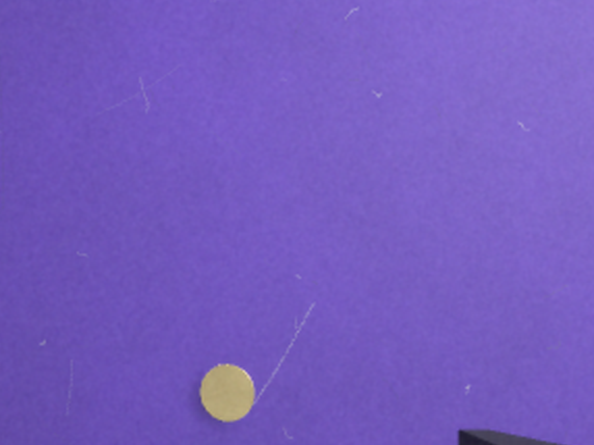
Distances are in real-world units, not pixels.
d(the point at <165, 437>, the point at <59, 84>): 0.177 m
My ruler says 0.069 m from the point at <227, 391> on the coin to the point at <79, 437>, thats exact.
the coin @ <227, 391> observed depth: 0.272 m
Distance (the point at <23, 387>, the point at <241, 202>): 0.132 m
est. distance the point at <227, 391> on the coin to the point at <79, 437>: 0.069 m
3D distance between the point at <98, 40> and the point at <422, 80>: 0.161 m
